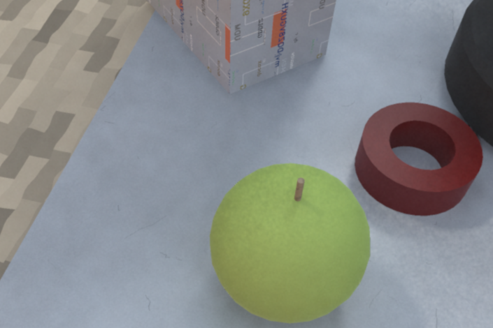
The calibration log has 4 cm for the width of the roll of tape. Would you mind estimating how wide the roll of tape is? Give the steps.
Physical size ≈ 4.0 cm (your figure)
There's nothing to calculate: the width is 4.0 cm.
